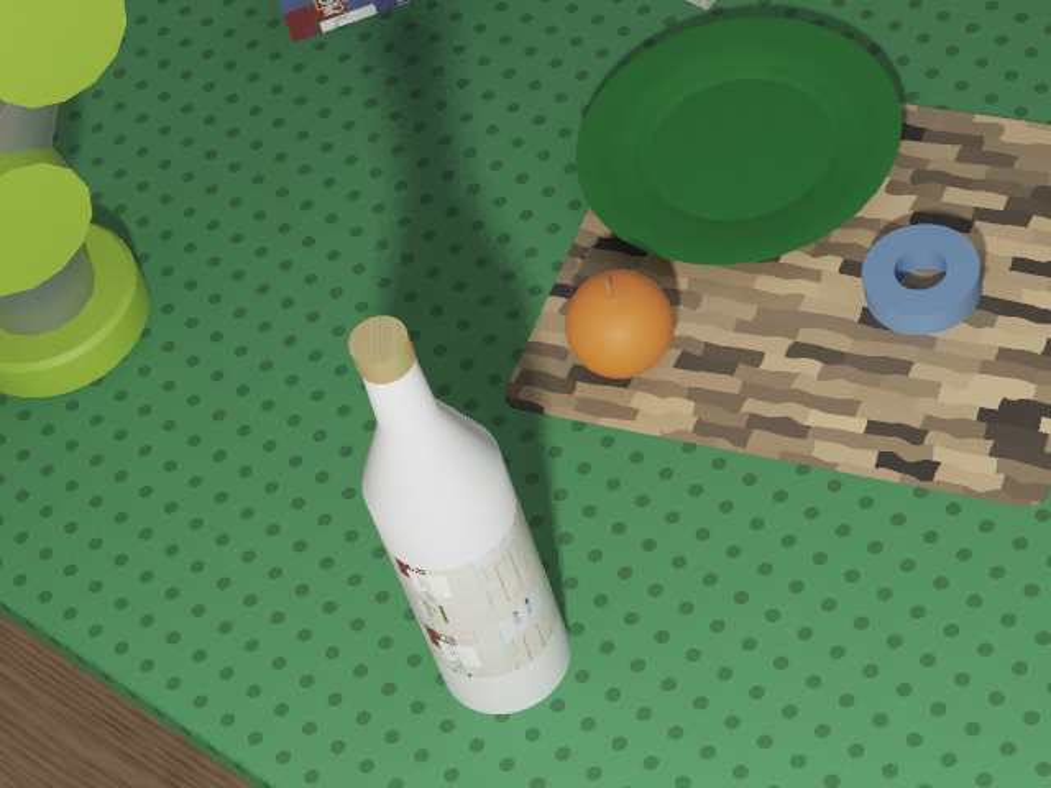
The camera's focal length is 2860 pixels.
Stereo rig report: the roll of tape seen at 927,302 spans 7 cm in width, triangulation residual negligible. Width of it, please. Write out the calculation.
Real size ≈ 7.0 cm (as stated)
Answer: 7.0 cm
